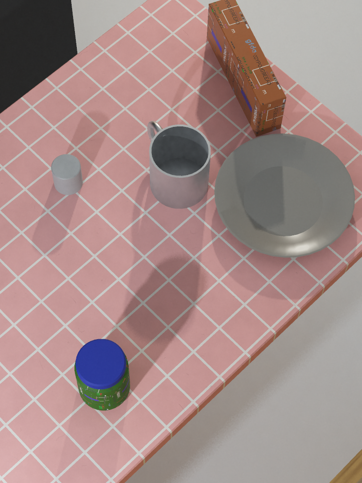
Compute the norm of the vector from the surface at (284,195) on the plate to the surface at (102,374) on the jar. Approximately 0.4 metres.
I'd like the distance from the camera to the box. Somewhere near 1.56 metres.
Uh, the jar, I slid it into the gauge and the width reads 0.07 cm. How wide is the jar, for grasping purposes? That 0.07 cm doesn't fit this picture. I'd estimate 0.07 metres.
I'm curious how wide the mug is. That'd be about 0.08 metres.
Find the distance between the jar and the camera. Approximately 1.34 metres.
